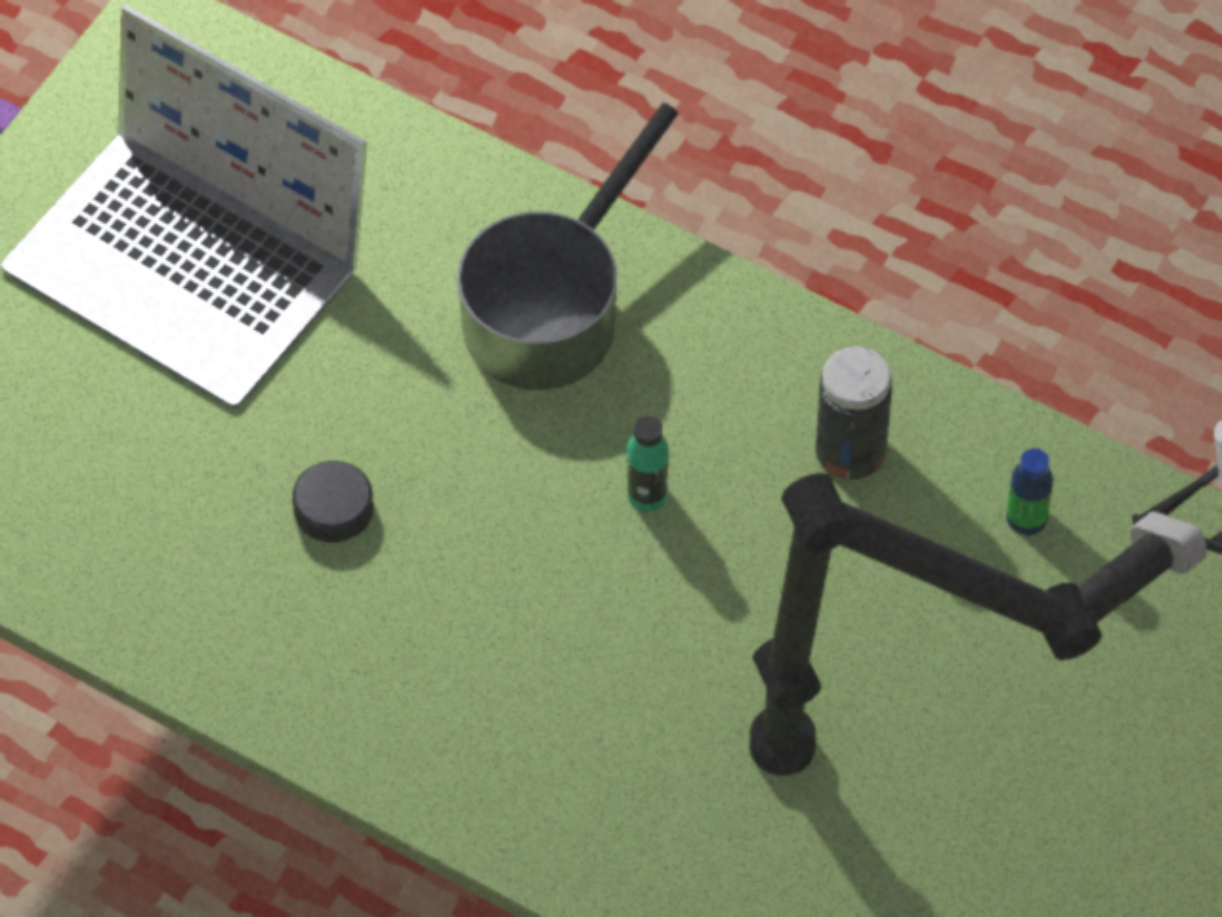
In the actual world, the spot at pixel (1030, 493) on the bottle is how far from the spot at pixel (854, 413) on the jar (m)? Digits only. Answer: 0.2
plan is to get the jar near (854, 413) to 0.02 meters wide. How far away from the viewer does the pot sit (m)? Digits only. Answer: 5.15
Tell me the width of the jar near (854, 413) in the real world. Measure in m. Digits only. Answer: 0.07
